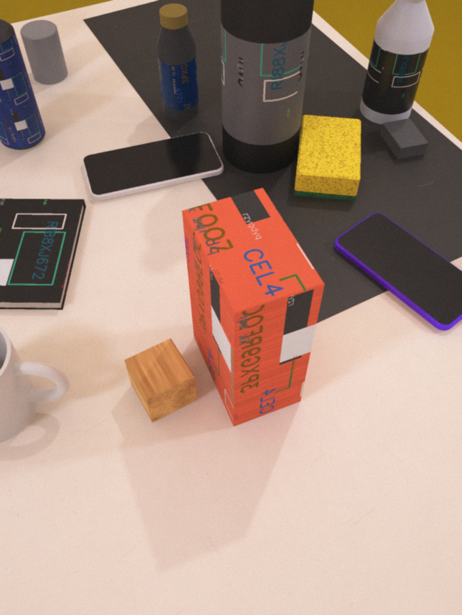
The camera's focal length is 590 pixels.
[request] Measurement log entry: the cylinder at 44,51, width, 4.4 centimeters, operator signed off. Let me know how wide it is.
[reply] 4.4 centimeters
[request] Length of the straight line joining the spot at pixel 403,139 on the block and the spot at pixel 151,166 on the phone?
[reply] 28.8 centimeters
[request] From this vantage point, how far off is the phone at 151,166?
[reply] 65.6 centimeters
